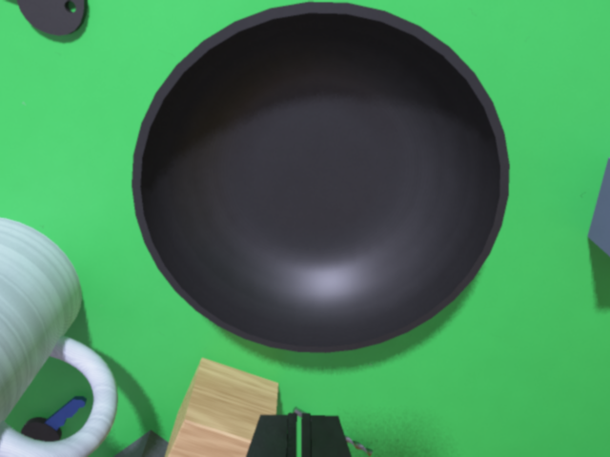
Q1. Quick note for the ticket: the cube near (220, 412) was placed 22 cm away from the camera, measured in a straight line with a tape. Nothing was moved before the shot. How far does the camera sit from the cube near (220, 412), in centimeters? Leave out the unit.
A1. 22

